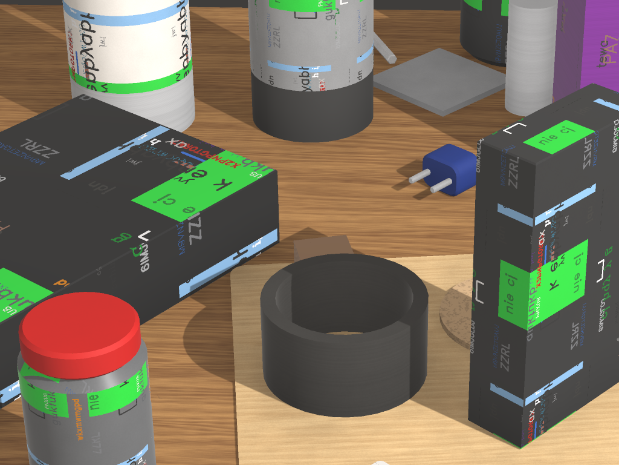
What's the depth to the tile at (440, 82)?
roughly 1.299 metres
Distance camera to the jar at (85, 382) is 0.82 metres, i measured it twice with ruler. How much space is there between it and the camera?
0.82 metres
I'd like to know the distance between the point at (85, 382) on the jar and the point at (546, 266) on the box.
roughly 0.235 metres
